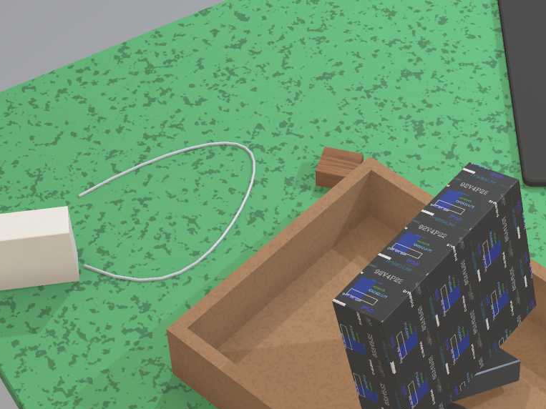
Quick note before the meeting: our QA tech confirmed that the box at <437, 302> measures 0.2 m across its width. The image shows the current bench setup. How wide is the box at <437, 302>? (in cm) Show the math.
Actual span = 20.0 cm, as given
So the width is 20.0 cm.
